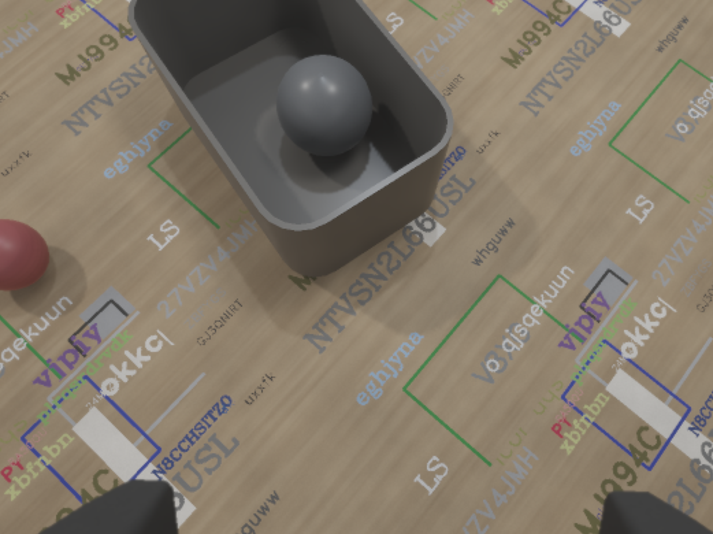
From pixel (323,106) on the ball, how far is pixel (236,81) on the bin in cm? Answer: 9.9 centimetres.
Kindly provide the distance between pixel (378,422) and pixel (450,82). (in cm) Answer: 23 centimetres.
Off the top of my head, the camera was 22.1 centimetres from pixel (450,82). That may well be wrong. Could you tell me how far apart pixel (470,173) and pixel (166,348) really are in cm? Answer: 21.5 centimetres.
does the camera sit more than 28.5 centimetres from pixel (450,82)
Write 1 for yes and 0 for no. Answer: 1
